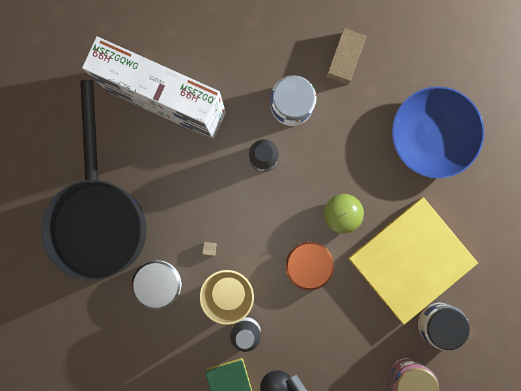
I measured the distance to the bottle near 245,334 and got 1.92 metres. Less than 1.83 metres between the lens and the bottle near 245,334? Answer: Nope.
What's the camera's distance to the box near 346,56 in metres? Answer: 2.06 metres.
